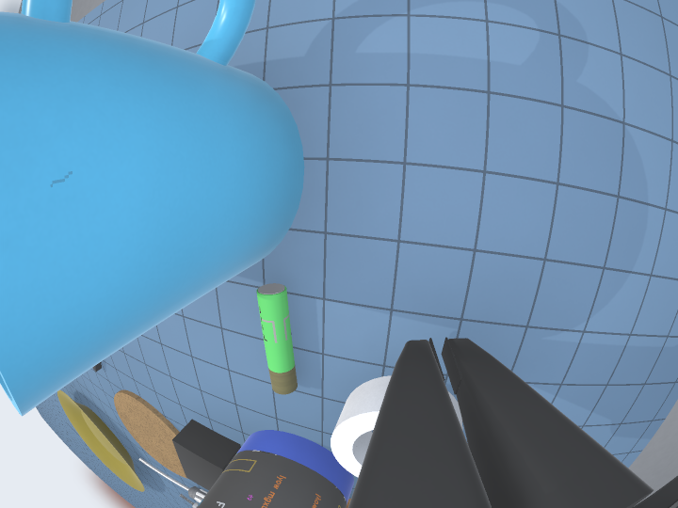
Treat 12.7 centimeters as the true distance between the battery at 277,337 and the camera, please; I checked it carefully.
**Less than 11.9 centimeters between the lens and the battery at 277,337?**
no

